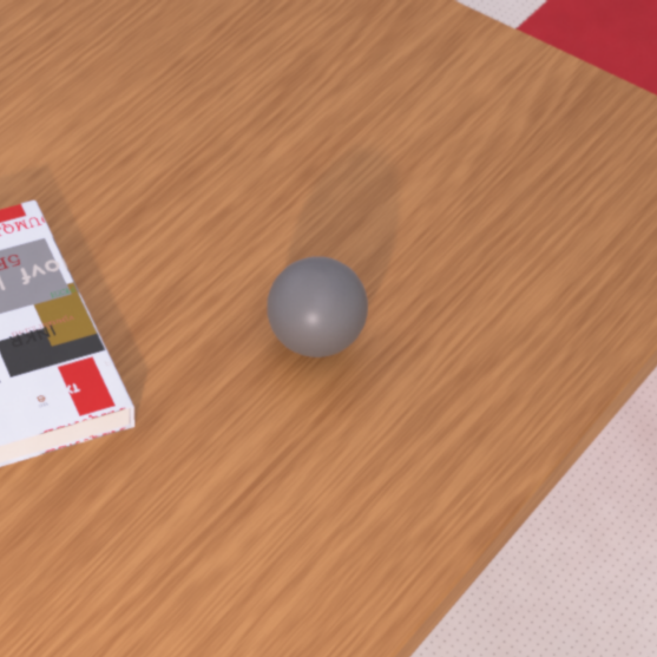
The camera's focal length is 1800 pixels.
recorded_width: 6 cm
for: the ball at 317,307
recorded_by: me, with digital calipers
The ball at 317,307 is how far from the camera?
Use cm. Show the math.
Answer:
True size ≈ 6.0 cm (from the question)
Opposite edges: (282, 342), (353, 271)
Apparent size = √((353 - 282)² + (342 - 271)²) = 100 px
Distance = focal length · true size / apparent size = 1800 · 6.0 / 100 = 108.0 cm
